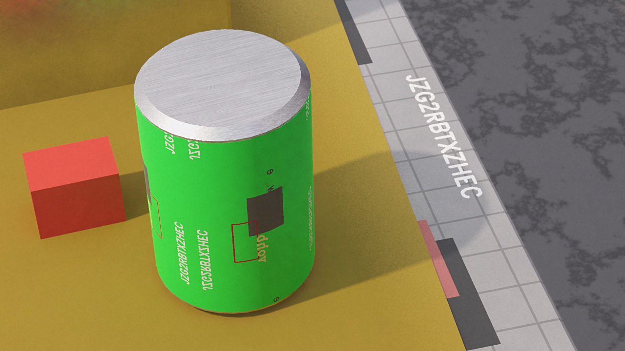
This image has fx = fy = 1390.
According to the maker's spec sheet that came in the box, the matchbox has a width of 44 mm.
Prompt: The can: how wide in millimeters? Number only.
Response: 72

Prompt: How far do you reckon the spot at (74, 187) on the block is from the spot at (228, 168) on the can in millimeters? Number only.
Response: 116

